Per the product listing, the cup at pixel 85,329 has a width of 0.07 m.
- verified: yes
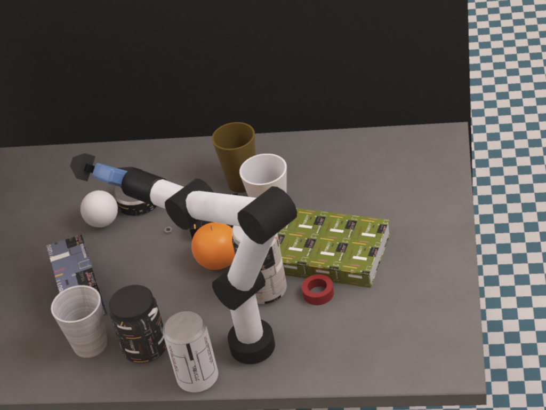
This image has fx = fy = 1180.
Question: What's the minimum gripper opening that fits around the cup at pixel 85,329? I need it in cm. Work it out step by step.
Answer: True span: about 7.0 cm (your figure)
No estimate is needed, so the answer is 7.0 cm.
